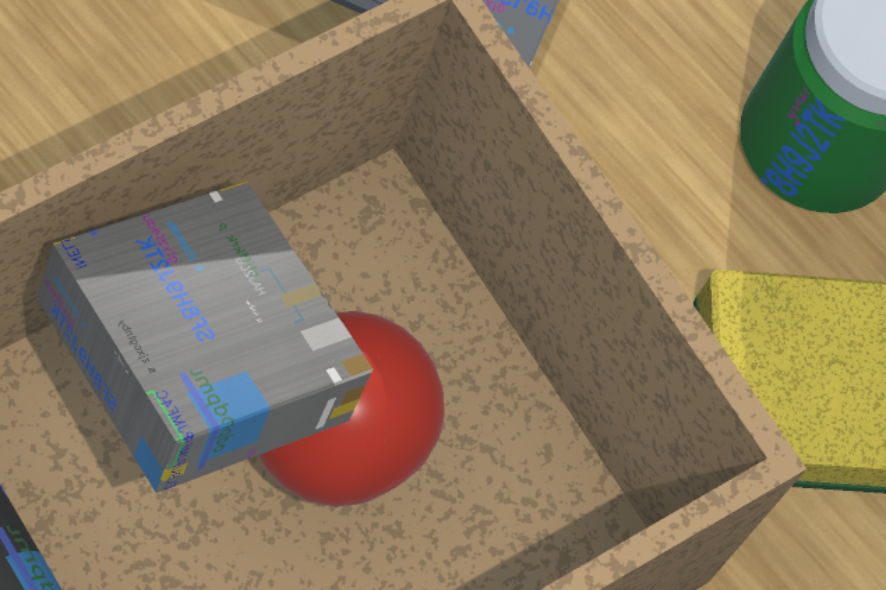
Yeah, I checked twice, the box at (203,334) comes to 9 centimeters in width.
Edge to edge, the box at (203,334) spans 9 centimeters.
